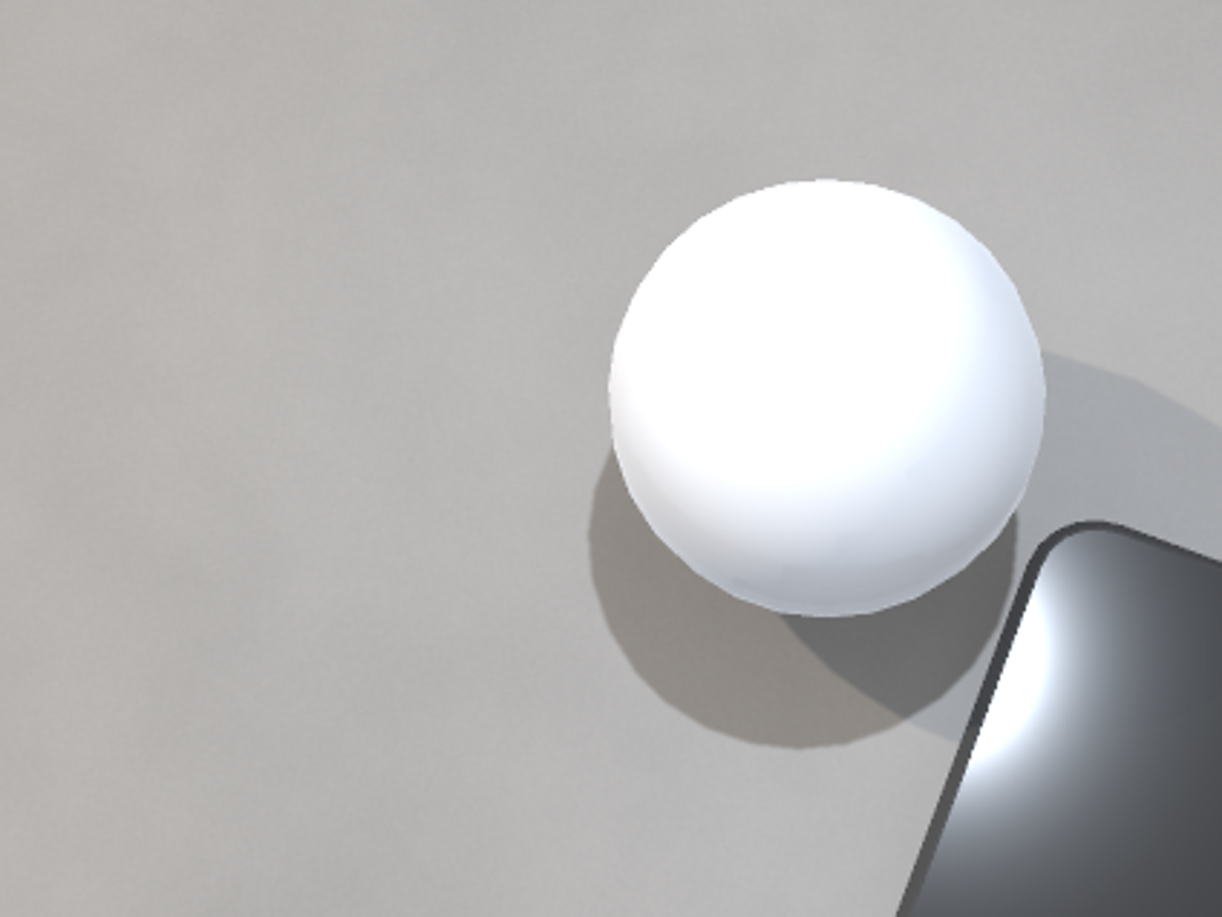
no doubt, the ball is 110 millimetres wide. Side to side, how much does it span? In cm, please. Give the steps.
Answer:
Physical size ≈ 11.0 cm (from the question)
Answer: 11.0 cm
